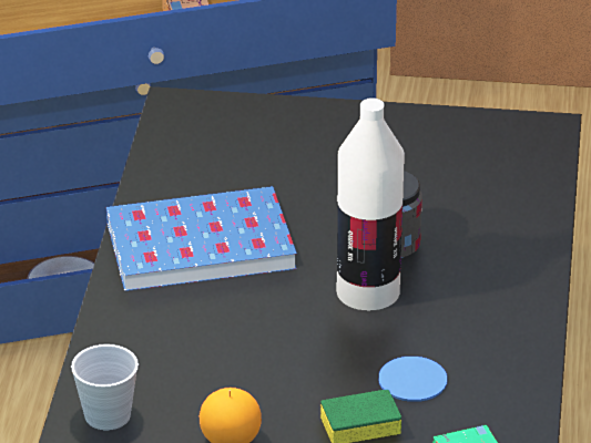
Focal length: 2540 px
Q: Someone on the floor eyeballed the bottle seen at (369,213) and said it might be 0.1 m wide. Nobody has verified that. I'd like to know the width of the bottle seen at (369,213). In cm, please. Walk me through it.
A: Distance from the camera: about 343.6 cm
Edge pixels: (338, 203), (402, 204)
Span in pixels = sqrt((402 - 338)^2 + (204 - 203)^2) = 64 px
Real span = distance from the camera * span in pixels / focal length = 343.6 * 64 / 2540 = 8.7 cm
